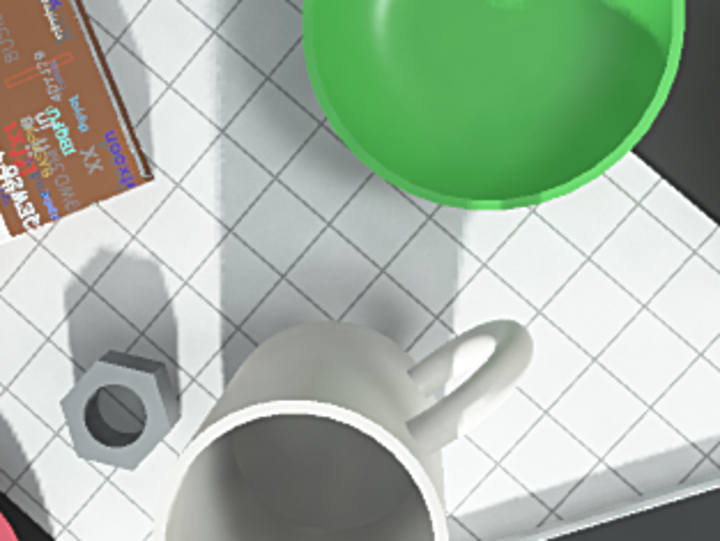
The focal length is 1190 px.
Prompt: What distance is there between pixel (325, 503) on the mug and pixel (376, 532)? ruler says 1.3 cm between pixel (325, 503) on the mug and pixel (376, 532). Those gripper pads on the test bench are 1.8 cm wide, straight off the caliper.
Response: 1.3 cm

